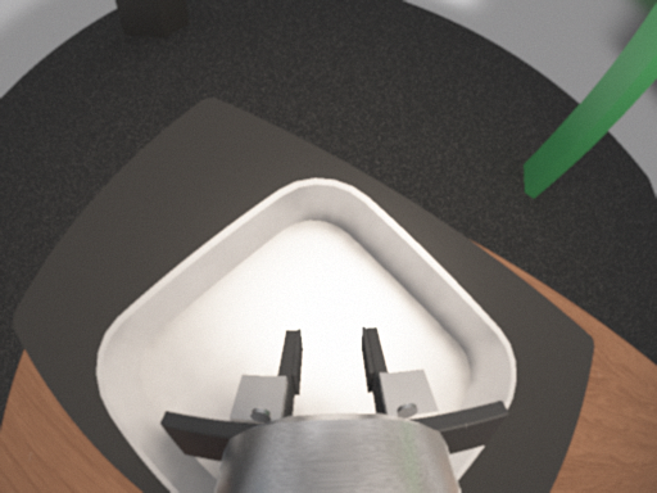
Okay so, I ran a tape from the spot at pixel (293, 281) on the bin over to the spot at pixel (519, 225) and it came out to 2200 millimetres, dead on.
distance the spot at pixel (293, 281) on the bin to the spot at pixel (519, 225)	2200 millimetres
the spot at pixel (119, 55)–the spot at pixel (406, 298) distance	4055 millimetres
